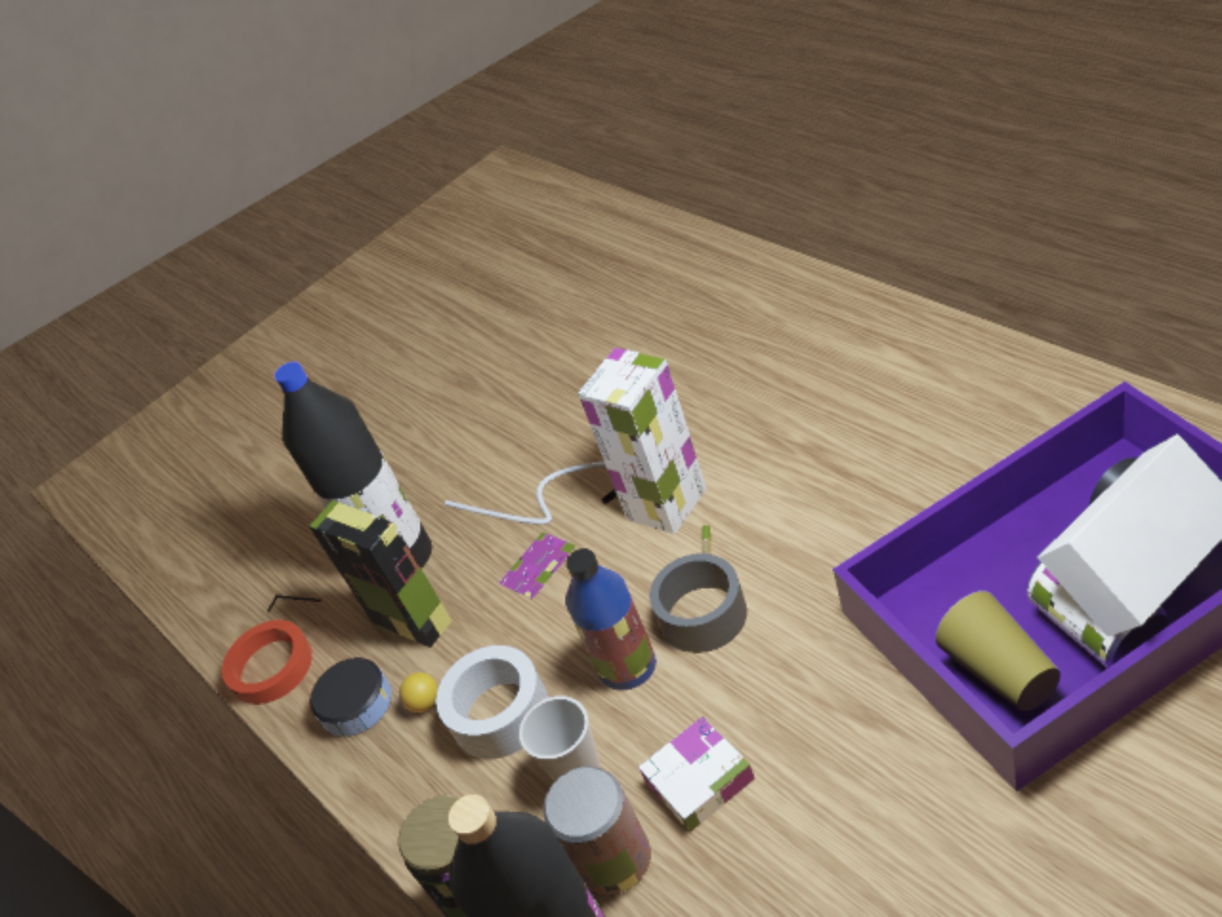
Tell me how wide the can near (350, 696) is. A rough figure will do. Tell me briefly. Roughly 8 cm.
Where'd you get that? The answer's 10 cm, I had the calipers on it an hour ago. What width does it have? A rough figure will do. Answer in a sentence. The stated value is 10 cm.
